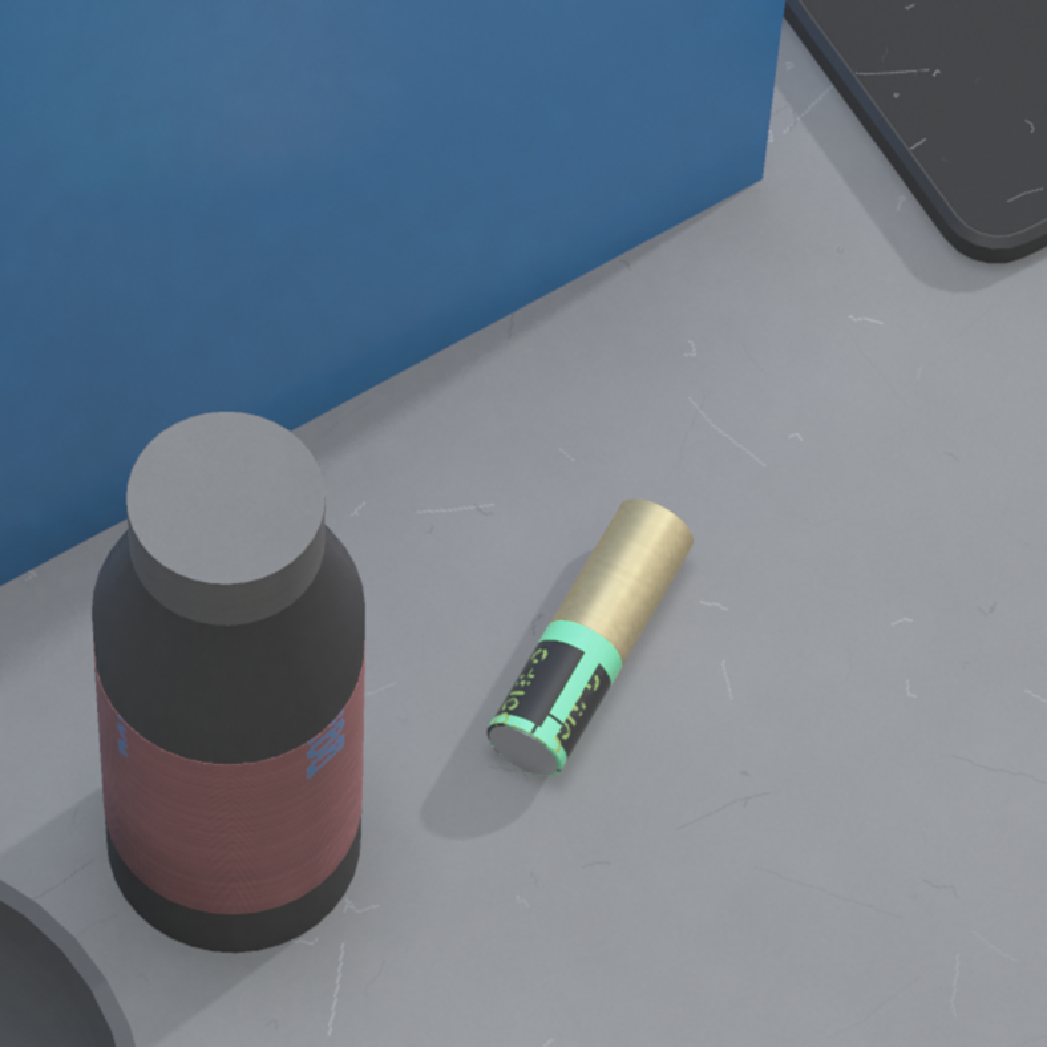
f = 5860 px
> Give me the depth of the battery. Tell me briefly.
Measured from the camera, the battery is 987 mm away.
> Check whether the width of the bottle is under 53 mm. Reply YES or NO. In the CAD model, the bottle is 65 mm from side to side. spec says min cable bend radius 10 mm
NO
